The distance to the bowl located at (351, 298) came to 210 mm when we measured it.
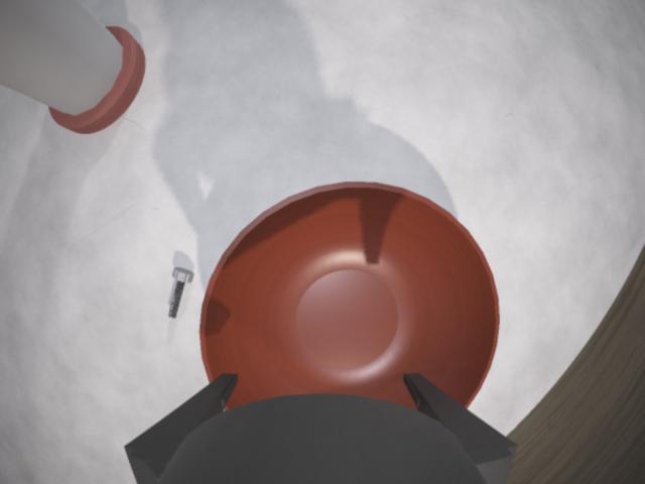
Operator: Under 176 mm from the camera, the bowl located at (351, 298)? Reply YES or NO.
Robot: NO
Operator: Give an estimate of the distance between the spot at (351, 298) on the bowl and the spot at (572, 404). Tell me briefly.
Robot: It comes to 1704 mm.
